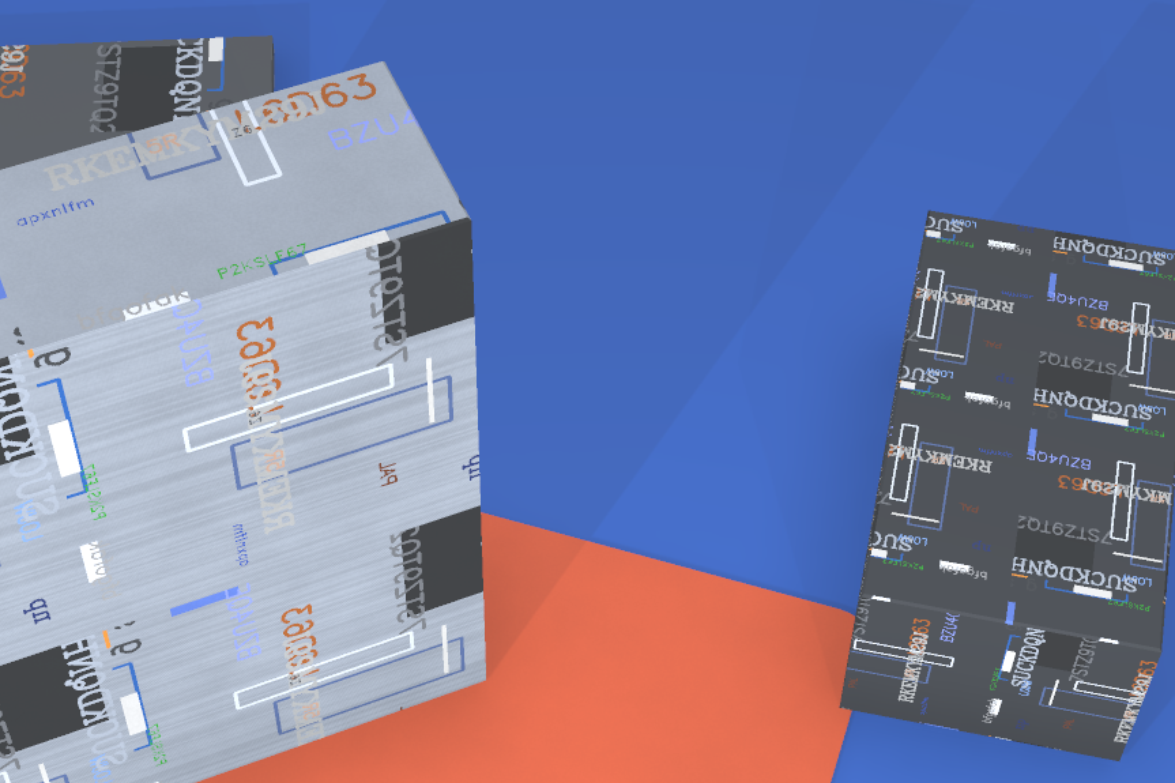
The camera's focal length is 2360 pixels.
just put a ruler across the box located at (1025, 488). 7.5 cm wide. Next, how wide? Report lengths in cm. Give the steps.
Actual size = 7.5 cm (given)
Answer: 7.5 cm
